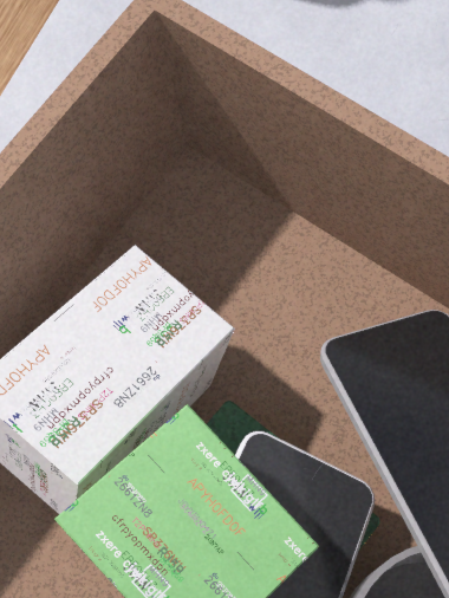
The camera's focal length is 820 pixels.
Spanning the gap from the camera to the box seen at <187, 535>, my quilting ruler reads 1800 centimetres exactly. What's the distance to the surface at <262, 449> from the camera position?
Around 40.2 centimetres

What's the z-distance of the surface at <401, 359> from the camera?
Around 39.4 centimetres

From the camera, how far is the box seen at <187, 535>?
Roughly 33.3 centimetres. The 1800 centimetres figure must have the wrong number or unit.

